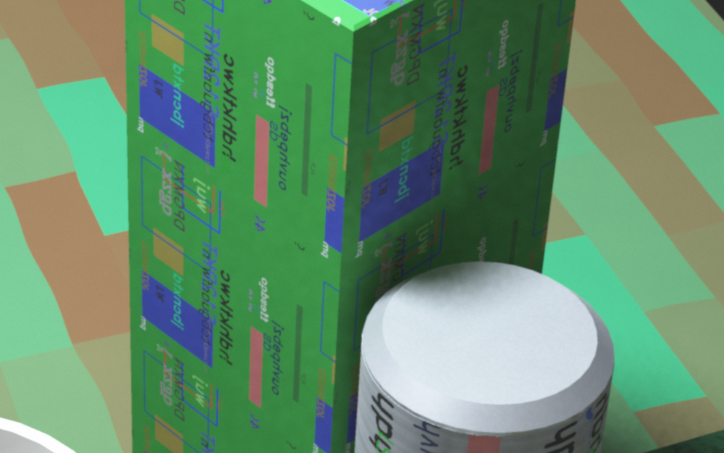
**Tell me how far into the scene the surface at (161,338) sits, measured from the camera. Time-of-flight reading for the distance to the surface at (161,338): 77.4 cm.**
77.4 cm

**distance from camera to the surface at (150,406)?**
approximately 79.8 cm

